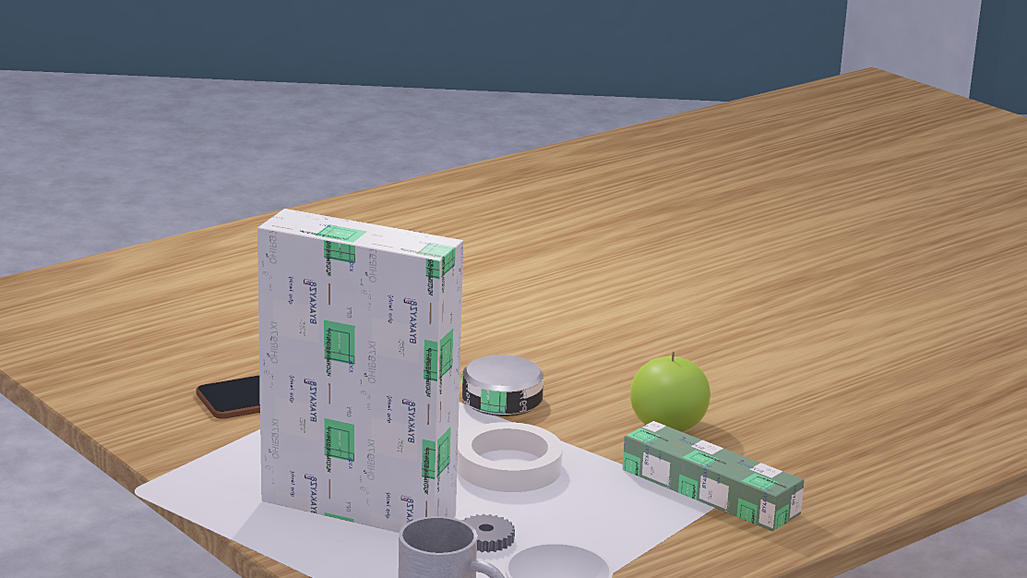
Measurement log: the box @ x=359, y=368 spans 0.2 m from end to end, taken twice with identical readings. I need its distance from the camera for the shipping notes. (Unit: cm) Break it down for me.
Real size ≈ 20.0 cm (your figure)
Edges: (352, 521), (361, 222)
Size in pixels = √((361 − 352)² + (521 − 222)²) = 299 px
Focal length ≈ 2170 px
Depth = focal length × real size / size in pixels = 2170 × 20.0 / 299 = 145.2 cm
